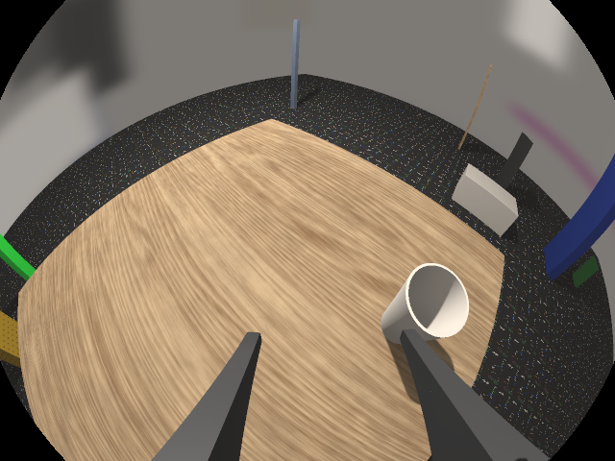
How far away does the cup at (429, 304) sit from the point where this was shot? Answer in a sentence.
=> Seen from the camera, the cup at (429, 304) lies at a depth of 22 centimetres.
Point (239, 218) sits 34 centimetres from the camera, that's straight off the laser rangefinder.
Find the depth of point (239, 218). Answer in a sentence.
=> Relative to the camera, point (239, 218) sits at a depth of 34 centimetres.
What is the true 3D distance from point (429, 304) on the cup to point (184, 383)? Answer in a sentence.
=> Between point (429, 304) on the cup and point (184, 383), the distance is 31.7 centimetres.
